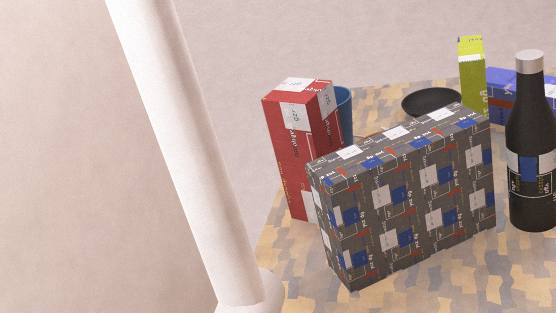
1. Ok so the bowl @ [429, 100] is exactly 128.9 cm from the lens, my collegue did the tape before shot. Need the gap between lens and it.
128.9 cm
